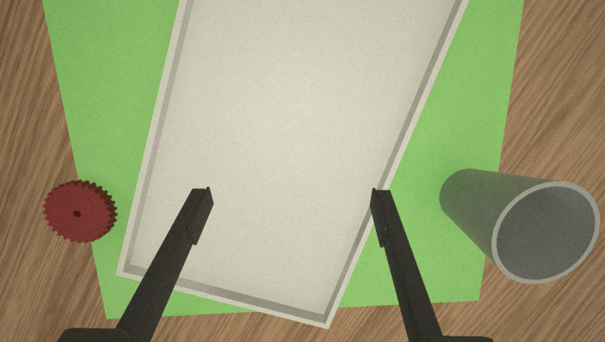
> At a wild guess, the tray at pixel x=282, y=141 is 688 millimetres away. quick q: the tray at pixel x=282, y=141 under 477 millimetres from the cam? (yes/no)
Yes.
